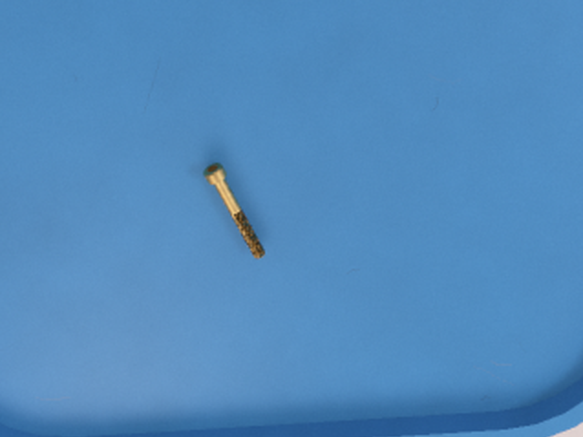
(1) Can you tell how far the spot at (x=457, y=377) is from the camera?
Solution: 24.2cm
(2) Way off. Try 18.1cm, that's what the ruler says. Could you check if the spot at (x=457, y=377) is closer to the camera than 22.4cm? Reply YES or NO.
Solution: YES
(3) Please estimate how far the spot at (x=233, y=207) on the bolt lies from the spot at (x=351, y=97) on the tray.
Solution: 2.7cm
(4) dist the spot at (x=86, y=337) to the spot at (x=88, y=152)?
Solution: 4cm
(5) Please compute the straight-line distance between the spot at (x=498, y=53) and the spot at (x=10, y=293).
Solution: 9.4cm
